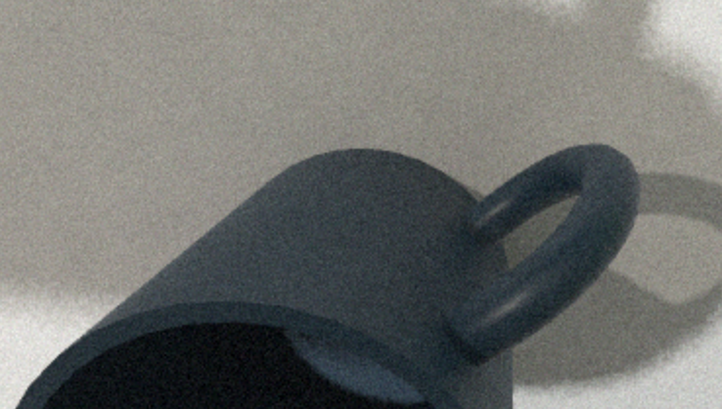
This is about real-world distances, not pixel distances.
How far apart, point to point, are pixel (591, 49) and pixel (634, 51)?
1 centimetre
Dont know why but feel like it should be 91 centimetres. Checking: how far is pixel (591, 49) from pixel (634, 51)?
1 centimetre
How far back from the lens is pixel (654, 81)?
17 centimetres
